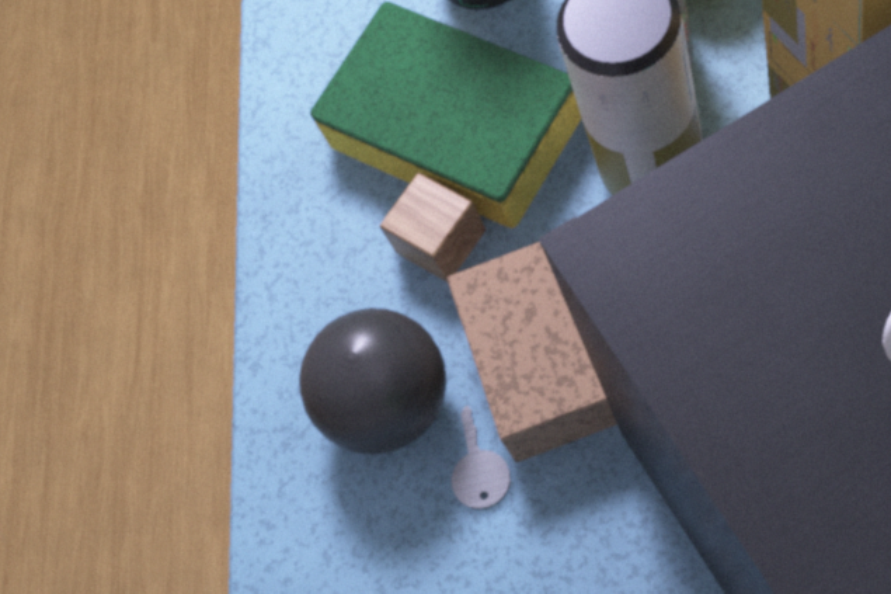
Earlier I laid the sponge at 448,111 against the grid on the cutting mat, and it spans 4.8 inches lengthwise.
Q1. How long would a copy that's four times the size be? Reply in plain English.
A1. That comes to 19.2 inches.

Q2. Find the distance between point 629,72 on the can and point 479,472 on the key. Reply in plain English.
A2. I get 8.1 inches.

